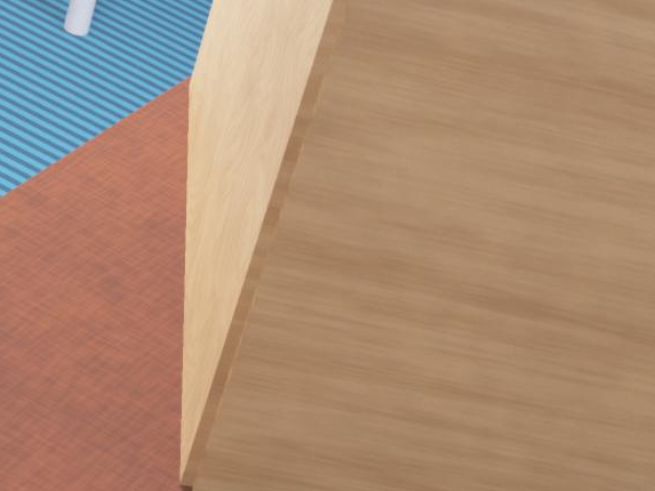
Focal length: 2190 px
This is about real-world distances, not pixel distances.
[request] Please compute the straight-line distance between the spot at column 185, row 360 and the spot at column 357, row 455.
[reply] 83 millimetres
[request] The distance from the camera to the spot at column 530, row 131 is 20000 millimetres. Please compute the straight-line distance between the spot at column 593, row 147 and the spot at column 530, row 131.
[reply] 18 millimetres
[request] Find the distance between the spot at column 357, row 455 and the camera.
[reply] 662 millimetres
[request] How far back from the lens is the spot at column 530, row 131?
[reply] About 603 millimetres, going by the photo. Is 20000 millimetres a typo?
